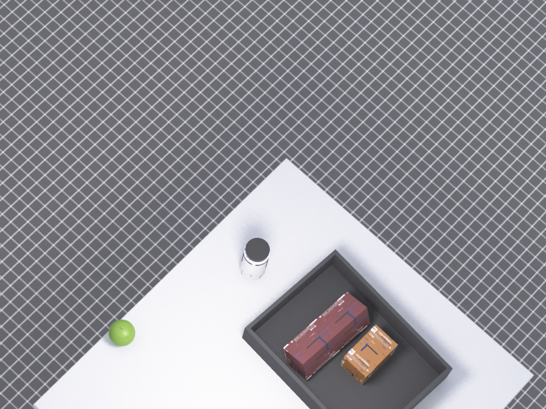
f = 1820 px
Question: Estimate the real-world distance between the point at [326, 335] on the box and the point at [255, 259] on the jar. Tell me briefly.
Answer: 0.25 meters or so.

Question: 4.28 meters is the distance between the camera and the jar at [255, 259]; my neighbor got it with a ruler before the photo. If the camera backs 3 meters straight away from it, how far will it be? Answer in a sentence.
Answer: It works out to 7.28 meters.

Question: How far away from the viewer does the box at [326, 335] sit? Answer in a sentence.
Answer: The depth is 4.28 meters.

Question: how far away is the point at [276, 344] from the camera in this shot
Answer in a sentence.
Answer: The camera is 4.35 meters from the point at [276, 344].

